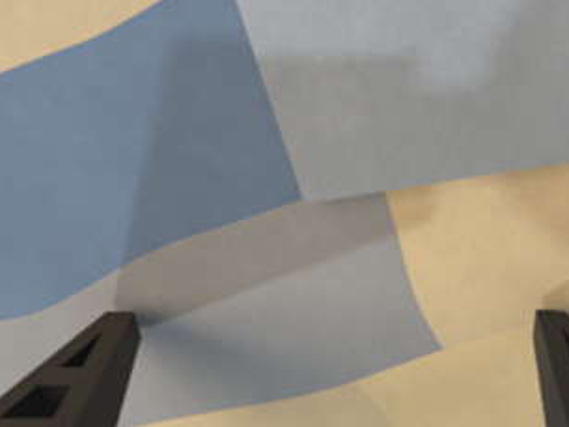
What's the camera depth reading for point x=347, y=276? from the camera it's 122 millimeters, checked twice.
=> 122 millimeters
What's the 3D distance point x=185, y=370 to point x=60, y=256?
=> 31 millimeters
